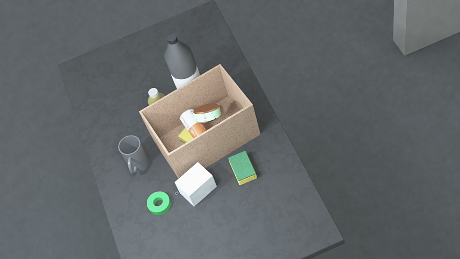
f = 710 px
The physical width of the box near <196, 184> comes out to 11 cm.
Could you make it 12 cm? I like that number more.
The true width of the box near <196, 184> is 11 cm.
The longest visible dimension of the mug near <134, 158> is 12 cm.
